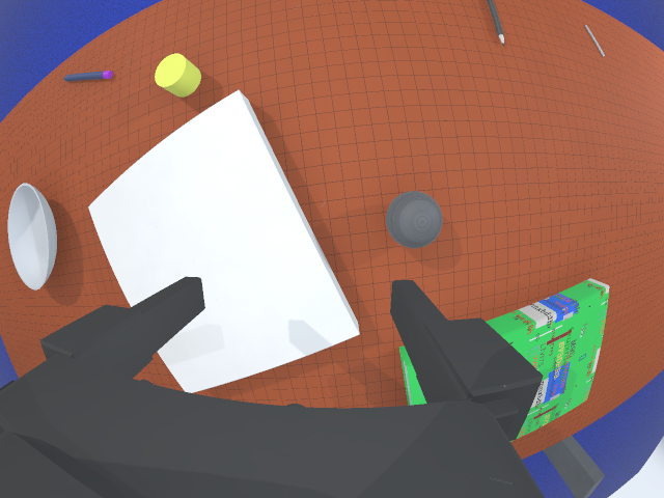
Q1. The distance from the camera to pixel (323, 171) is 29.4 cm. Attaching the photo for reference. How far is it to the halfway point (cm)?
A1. Going by the figure you gave, it's 14.7 centimeters.

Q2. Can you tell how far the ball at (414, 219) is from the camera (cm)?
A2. That's 24.4 centimeters.

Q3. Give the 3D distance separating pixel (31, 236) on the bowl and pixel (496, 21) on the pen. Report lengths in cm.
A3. I get 84.4 centimeters.

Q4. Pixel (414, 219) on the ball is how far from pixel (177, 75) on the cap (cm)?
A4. Straight line: 29.7 centimeters.

